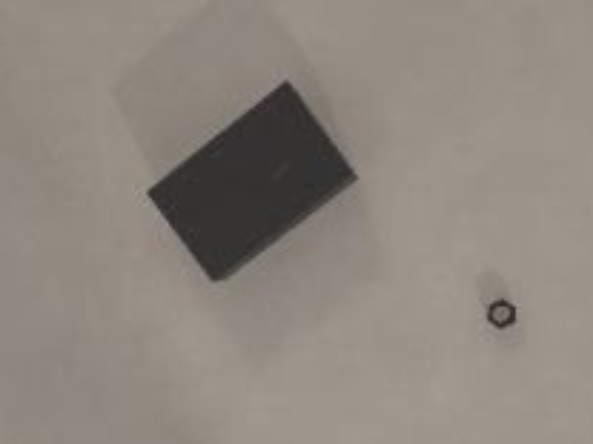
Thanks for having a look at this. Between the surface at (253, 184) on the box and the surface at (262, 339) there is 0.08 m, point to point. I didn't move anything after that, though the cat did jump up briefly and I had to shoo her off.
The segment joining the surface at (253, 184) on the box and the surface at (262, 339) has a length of 0.08 m.
